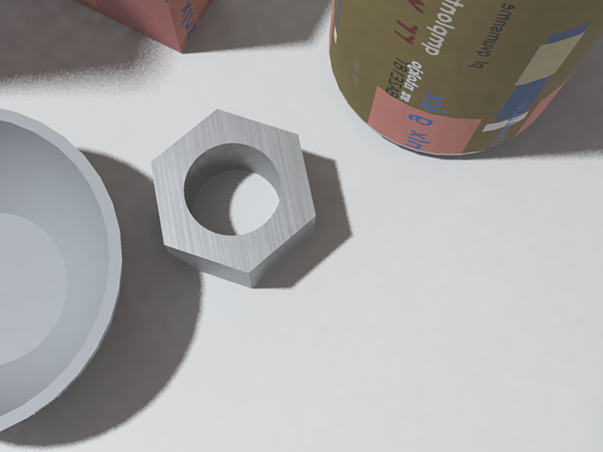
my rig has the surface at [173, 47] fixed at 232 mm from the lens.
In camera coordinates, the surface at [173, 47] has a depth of 232 mm.
